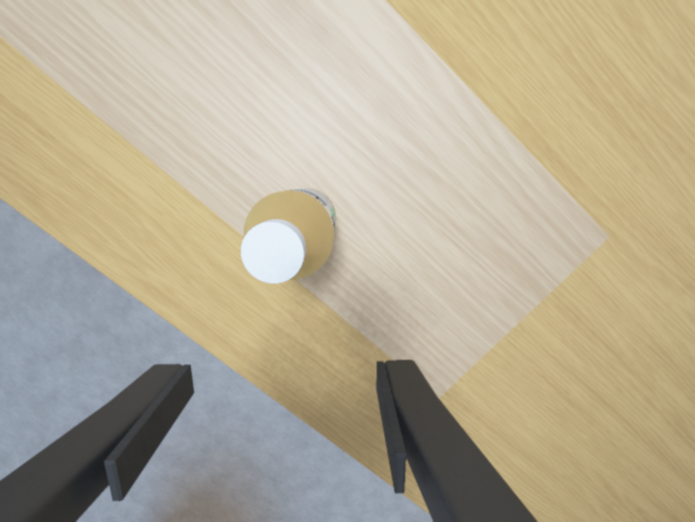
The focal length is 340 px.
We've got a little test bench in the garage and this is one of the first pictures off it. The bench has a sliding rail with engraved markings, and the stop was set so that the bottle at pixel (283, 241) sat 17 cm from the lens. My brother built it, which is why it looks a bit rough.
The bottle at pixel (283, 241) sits 17 cm from the camera.
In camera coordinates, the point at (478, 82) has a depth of 31.8 cm.
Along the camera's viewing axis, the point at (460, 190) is 34 cm out.
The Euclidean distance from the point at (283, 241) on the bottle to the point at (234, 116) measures 21 cm.
